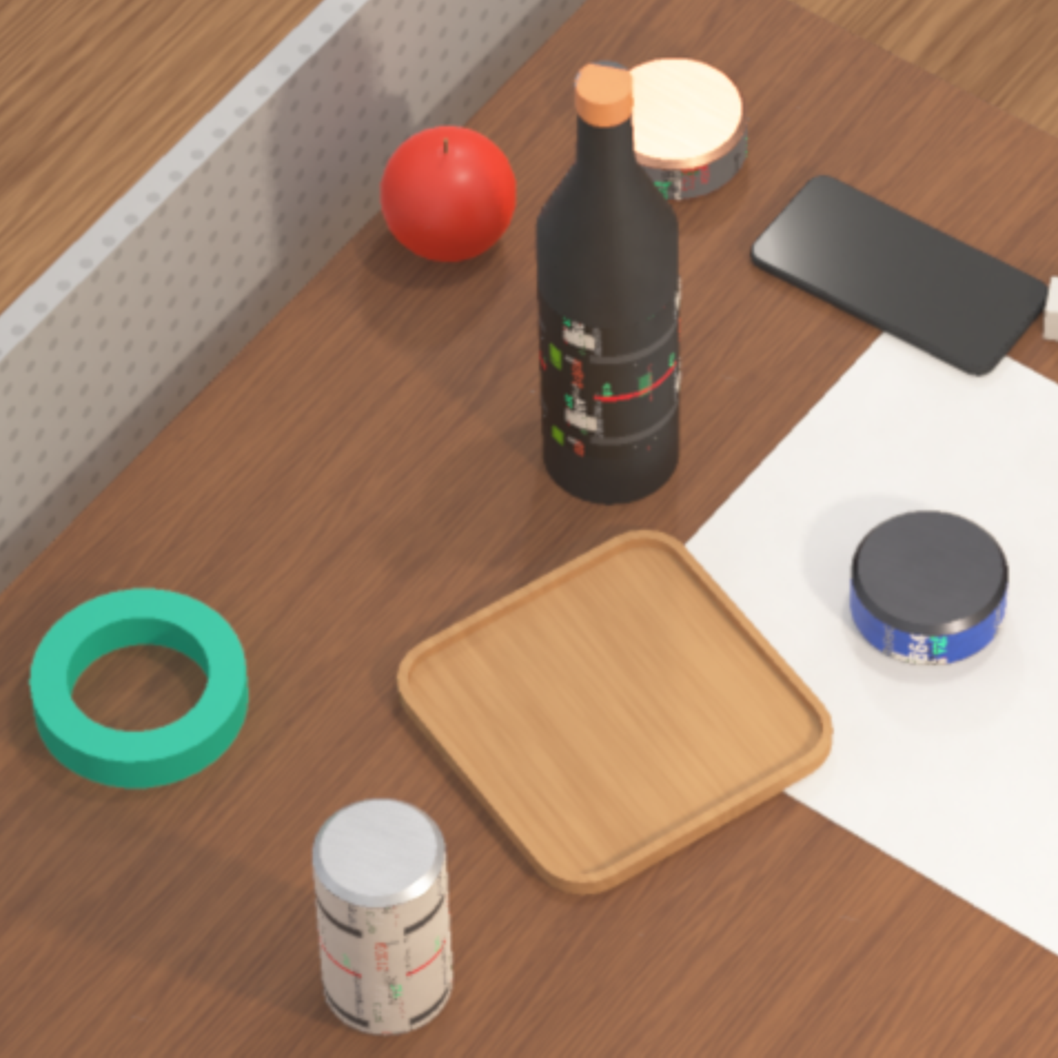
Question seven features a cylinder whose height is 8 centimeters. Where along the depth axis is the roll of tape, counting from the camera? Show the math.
Actual span ≈ 11.4 cm
Edge pixels: (32, 688), (247, 688)
Apparent span = 247 − 32 = 215 px
Focal length ≈ 5990 px
Depth = focal length × actual span ÷ apparent span = 5990 × 11.4 ÷ 215 = 317.6 cm
